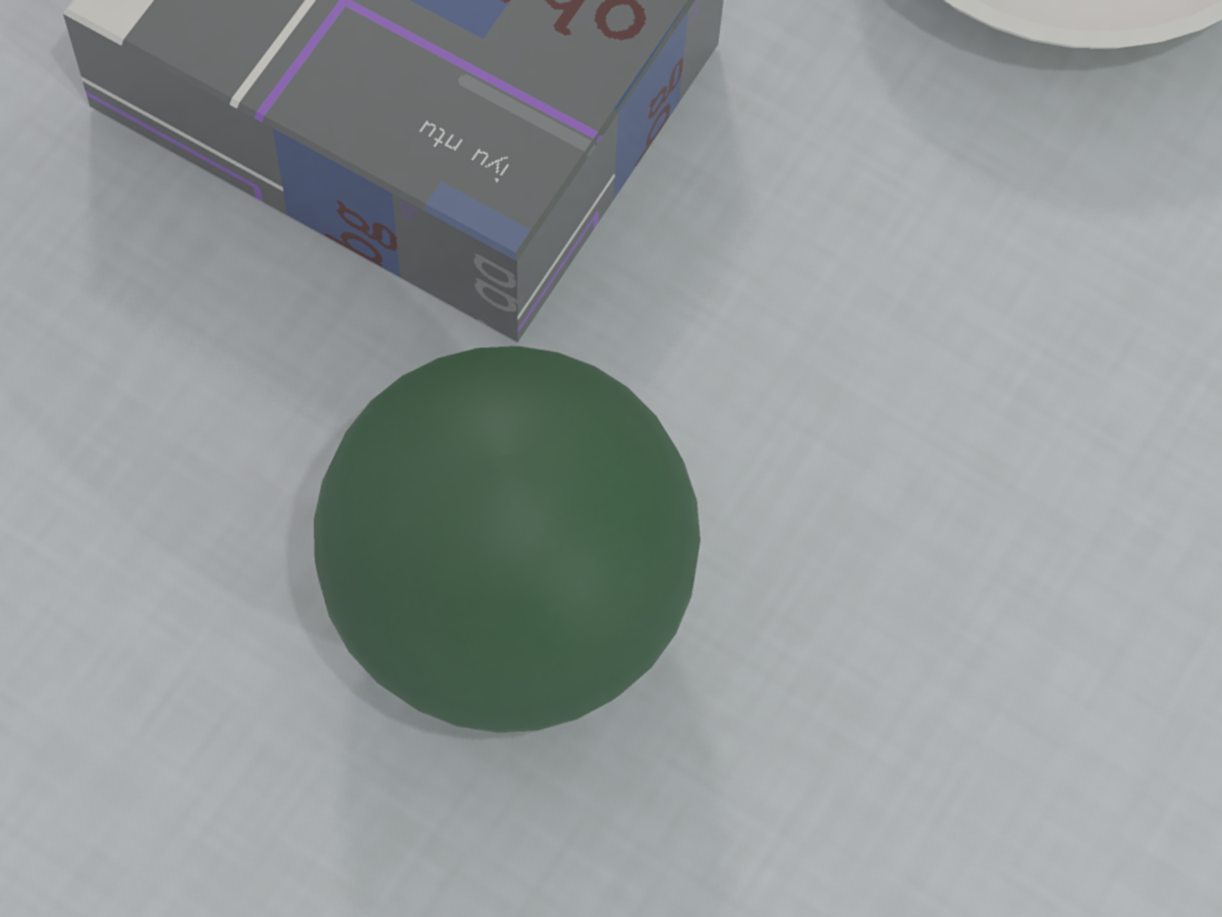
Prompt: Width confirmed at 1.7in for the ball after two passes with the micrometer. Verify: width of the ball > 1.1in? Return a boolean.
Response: True

